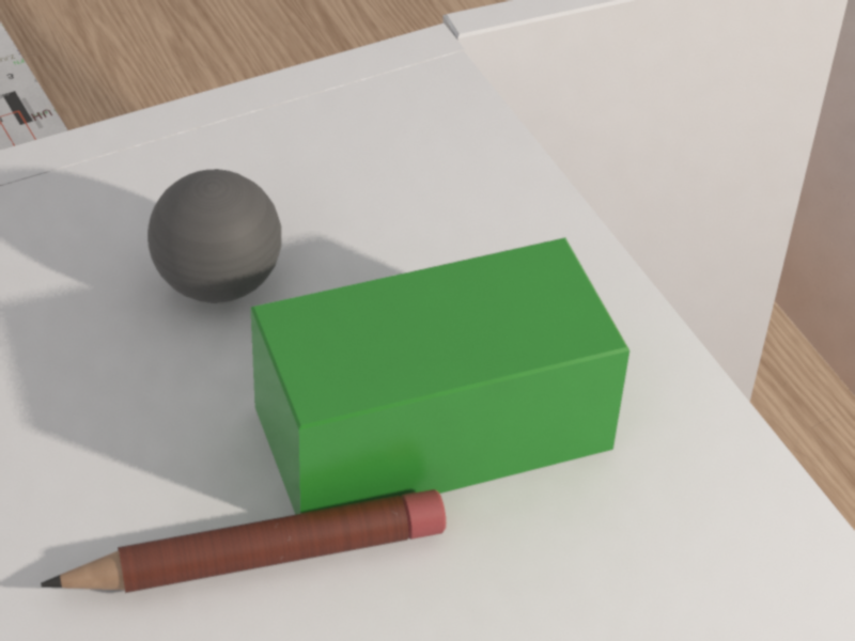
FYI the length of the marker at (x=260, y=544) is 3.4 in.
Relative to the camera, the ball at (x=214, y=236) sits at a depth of 17.2 in.
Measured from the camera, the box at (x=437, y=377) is 15.7 in away.
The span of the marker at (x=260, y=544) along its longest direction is 3.4 in.
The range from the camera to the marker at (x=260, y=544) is 15.7 in.
